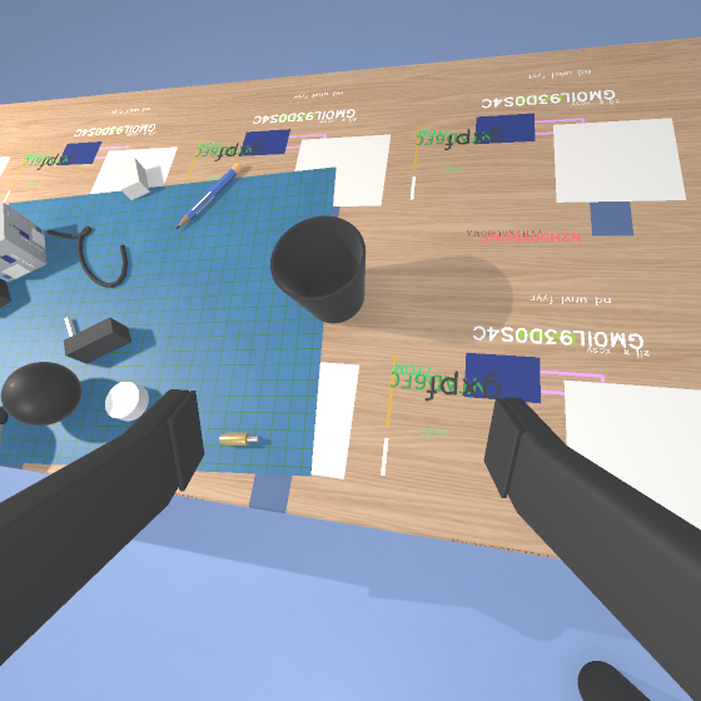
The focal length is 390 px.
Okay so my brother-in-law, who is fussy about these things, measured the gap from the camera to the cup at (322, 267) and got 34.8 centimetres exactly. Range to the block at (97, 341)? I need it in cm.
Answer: 35.6 centimetres
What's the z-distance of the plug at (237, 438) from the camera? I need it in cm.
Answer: 31.2 centimetres
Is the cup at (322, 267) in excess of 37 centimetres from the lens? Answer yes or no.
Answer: no
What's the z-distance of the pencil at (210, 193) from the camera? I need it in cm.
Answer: 41.6 centimetres
